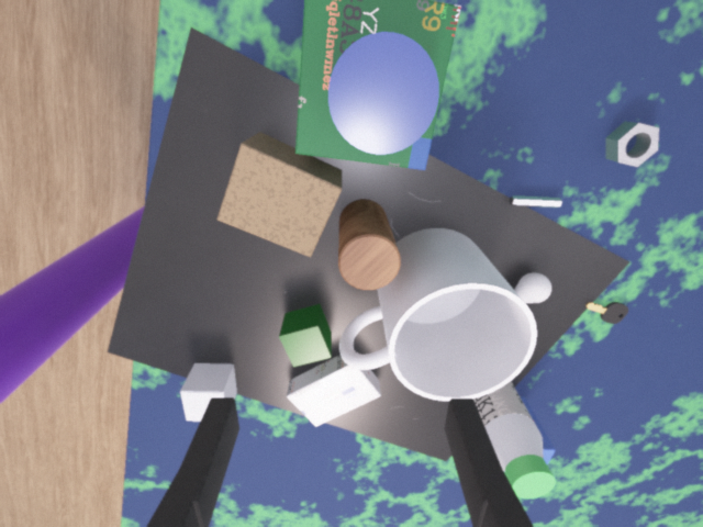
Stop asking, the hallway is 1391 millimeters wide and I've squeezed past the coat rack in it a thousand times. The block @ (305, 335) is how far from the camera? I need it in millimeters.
Approx. 282 millimeters
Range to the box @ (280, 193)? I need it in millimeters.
Approx. 211 millimeters
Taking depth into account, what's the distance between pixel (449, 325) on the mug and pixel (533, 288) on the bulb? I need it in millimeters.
Approx. 71 millimeters
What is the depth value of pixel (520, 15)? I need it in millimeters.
Approx. 221 millimeters
